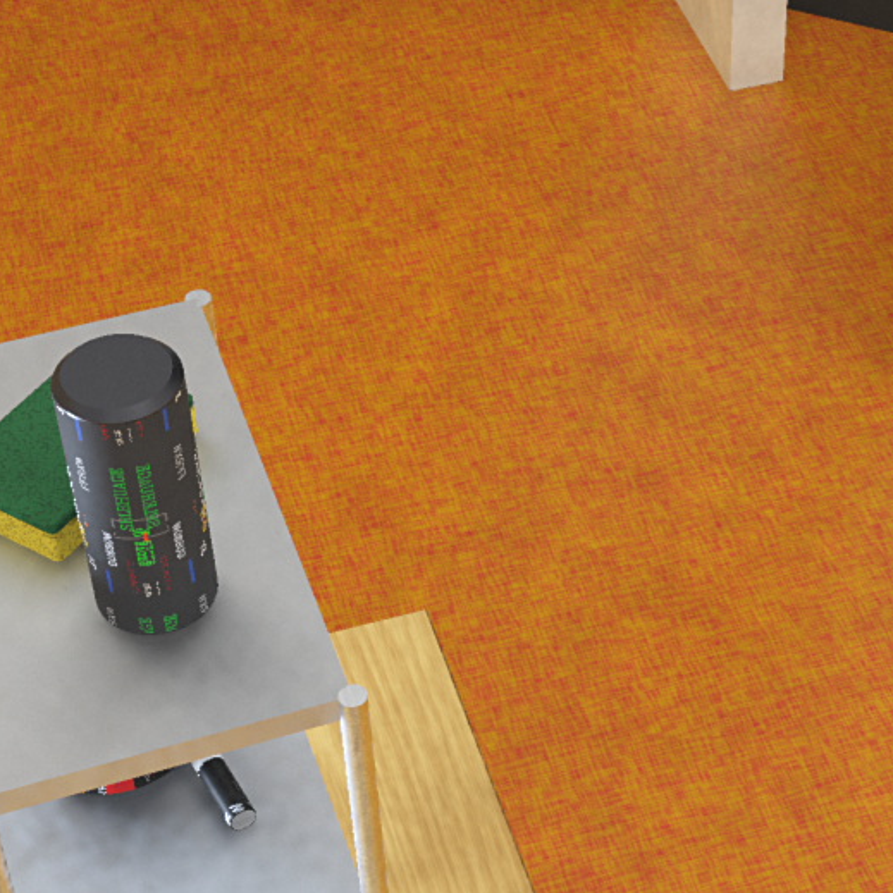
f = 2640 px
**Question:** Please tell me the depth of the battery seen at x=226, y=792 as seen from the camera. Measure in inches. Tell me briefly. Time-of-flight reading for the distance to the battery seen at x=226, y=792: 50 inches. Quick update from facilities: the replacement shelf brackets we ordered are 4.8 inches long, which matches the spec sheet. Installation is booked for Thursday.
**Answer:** The depth is 50 inches.

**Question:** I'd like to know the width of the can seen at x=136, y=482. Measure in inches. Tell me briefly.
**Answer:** 2 inches

